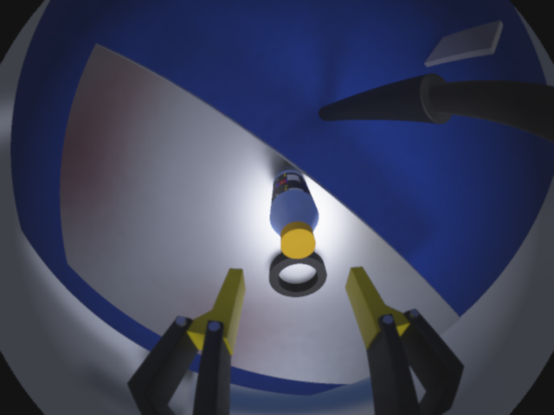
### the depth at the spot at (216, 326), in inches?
2.5 inches

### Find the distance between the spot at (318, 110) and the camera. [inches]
38.8 inches

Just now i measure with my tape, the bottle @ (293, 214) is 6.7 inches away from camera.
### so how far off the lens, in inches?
6.7 inches

